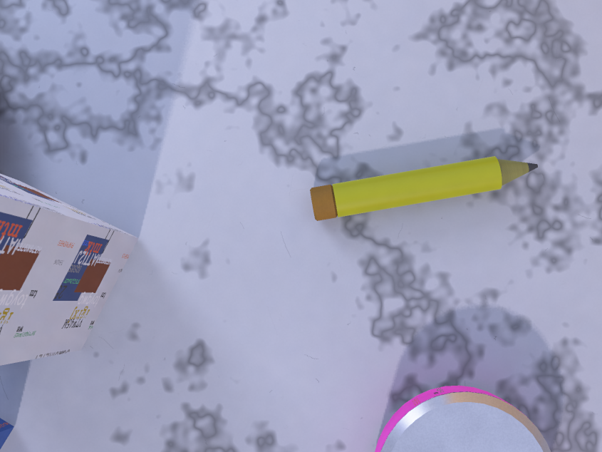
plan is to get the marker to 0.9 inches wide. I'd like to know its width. 0.7 inches.
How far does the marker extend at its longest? 4.6 inches.
